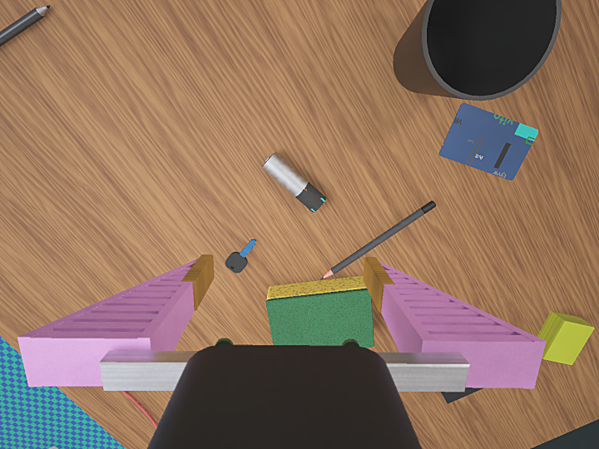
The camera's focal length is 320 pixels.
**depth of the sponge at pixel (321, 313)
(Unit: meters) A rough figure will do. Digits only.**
0.35

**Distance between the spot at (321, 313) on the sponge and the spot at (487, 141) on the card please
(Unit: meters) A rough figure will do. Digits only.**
0.25

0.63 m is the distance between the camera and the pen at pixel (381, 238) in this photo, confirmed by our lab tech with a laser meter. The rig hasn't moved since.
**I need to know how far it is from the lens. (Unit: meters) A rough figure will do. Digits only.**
0.63

